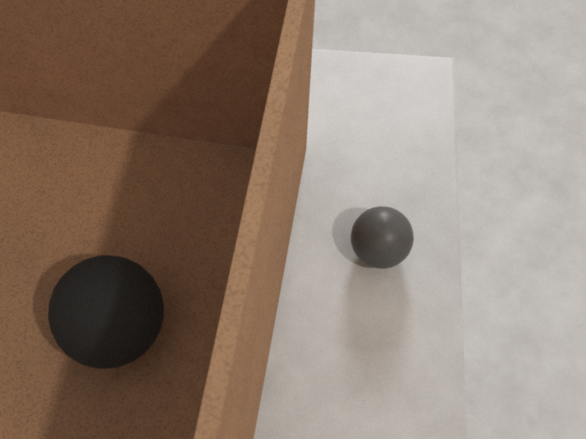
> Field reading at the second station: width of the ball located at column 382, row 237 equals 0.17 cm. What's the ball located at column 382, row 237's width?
0.17 cm can't be right. It looks like about 3.4 cm.
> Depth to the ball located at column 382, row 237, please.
The ball located at column 382, row 237 sits about 41.6 cm away.
